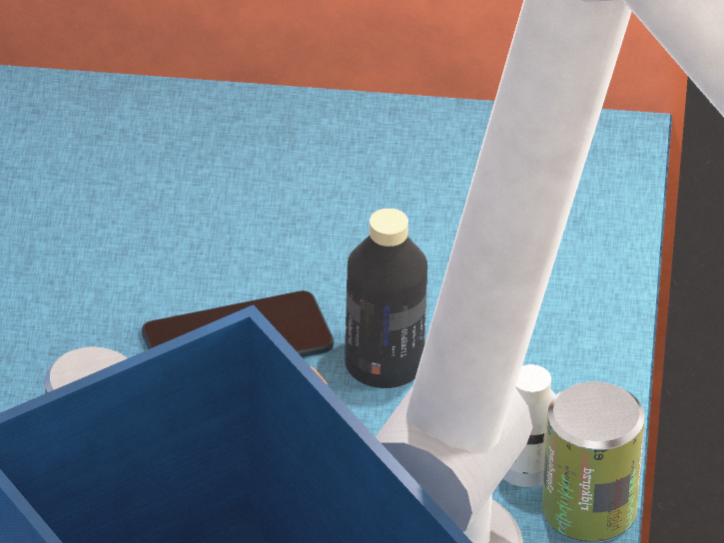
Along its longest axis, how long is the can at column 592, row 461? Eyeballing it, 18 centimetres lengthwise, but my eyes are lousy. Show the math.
Depth ≈ 413.3 cm
Endpoints: (587, 541), (598, 381)
Size in pixels = √((598 - 587)² + (541 - 381)²) = 160 px
Focal length ≈ 5360 px
True size = depth × size in pixels / focal length = 413.3 × 160 / 5360 = 12.3 cm
